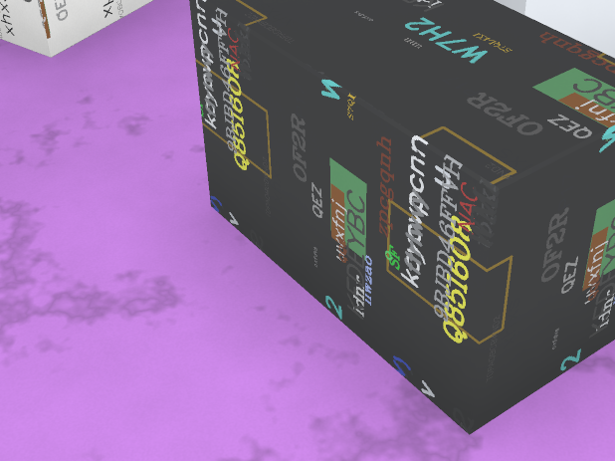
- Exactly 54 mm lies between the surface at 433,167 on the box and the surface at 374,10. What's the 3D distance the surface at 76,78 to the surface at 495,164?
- It comes to 185 mm.
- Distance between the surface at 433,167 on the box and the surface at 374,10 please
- Straight line: 54 mm.
